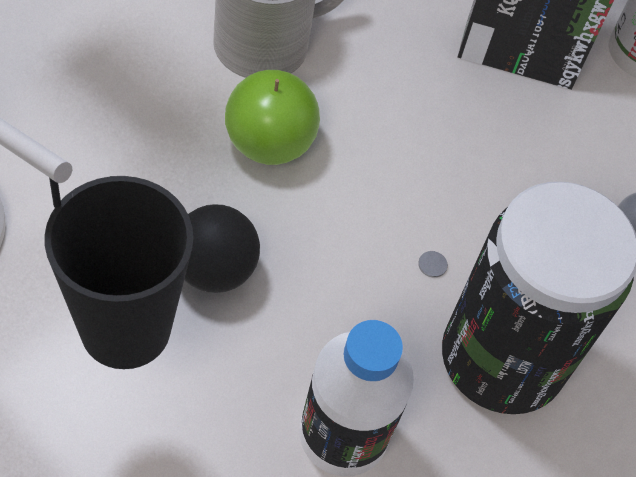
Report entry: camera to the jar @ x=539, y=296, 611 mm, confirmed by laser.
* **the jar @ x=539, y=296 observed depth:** 611 mm
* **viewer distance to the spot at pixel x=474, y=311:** 669 mm
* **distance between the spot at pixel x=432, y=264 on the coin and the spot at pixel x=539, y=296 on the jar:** 177 mm
